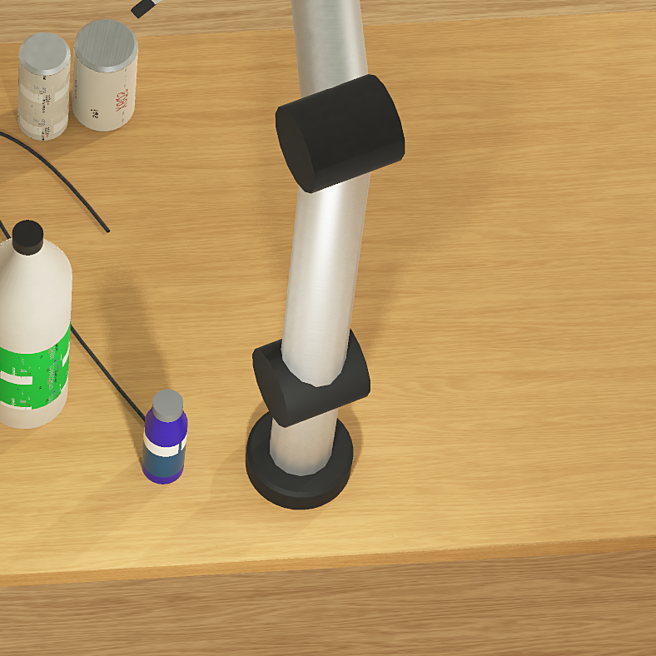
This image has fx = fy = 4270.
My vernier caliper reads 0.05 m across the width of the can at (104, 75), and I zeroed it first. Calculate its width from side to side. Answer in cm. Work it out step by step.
Real size ≈ 5.0 cm (from the question)
So the width is 5.0 cm.
